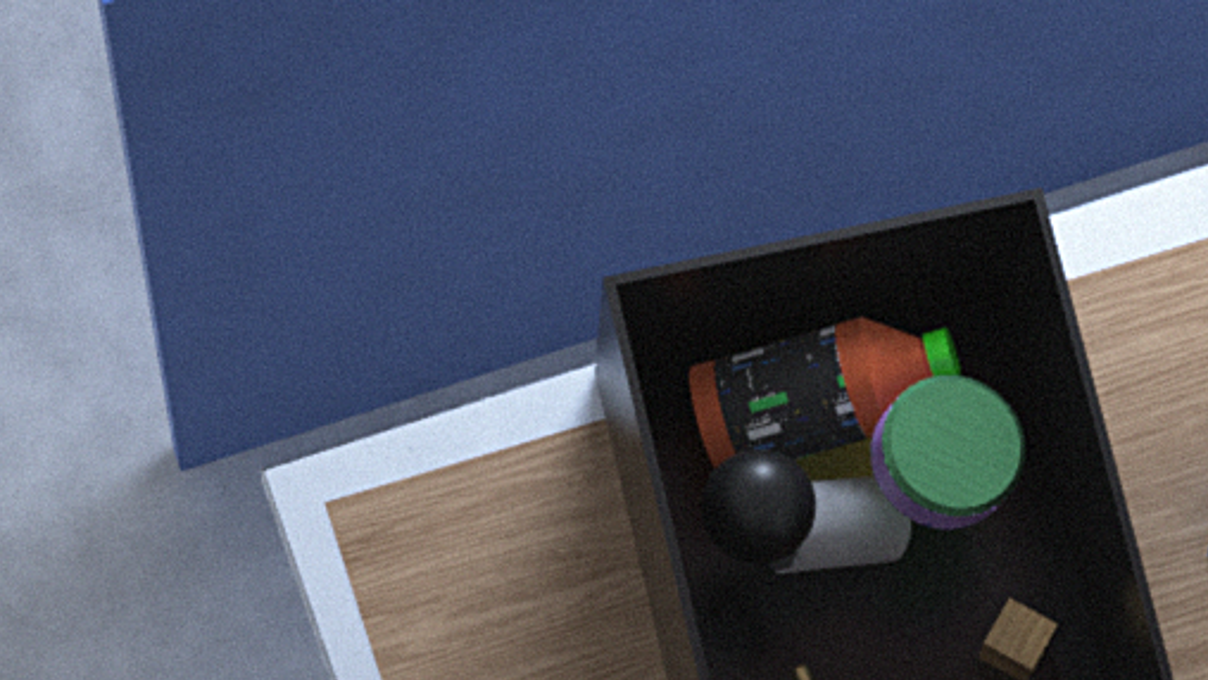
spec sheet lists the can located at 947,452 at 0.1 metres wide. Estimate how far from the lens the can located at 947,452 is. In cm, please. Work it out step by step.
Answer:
True size = 10.0 cm, as given
Edge pixels: (893, 505), (1001, 398)
Size in the image = sqrt((1001 - 893)**2 + (505 - 398)**2) = 152 px
Focal length ~ 5040 px
Distance = focal length * true size / size in the image = 5040 * 10.0 / 152 = 331.6 cm
